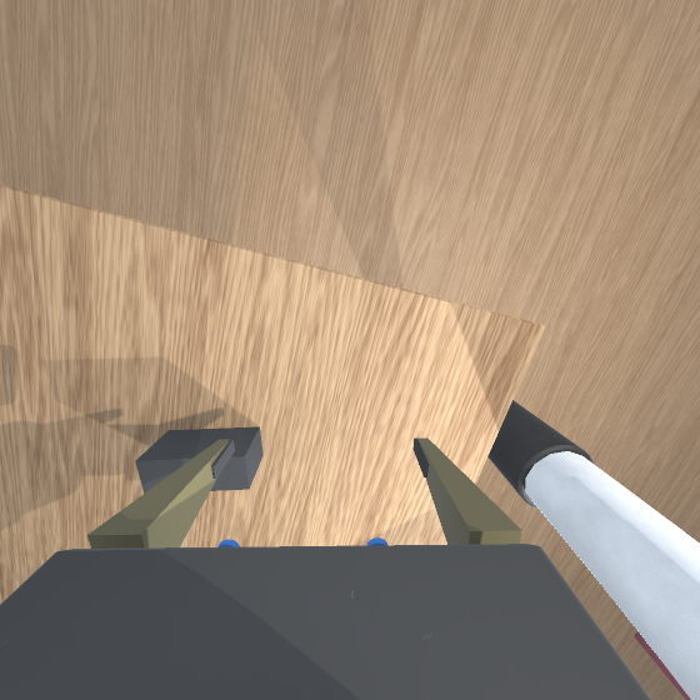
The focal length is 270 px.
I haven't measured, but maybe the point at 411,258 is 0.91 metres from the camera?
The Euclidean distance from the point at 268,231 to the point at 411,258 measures 0.56 metres.
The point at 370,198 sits 0.99 metres from the camera.
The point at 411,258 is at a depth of 1.05 metres.
